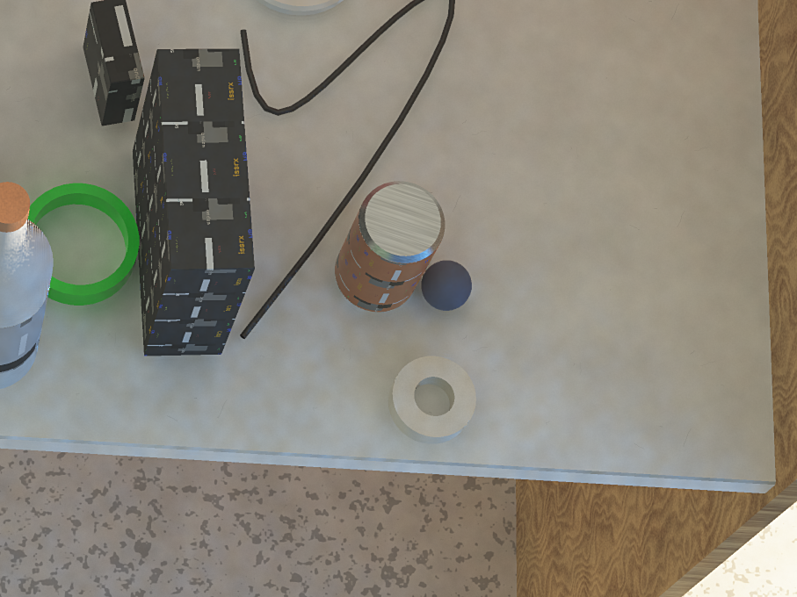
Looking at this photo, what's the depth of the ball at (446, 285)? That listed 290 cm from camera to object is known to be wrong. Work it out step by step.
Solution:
Real size ≈ 3.9 cm
Endpoints: (428, 267), (464, 303)
Size in the image = √((464 - 428)² + (303 - 267)²) = 51 px
Focal length ≈ 2810 px
Distance from the camera = focal length × real size / size in the image = 2810 × 3.9 / 51 = 214.9 cm
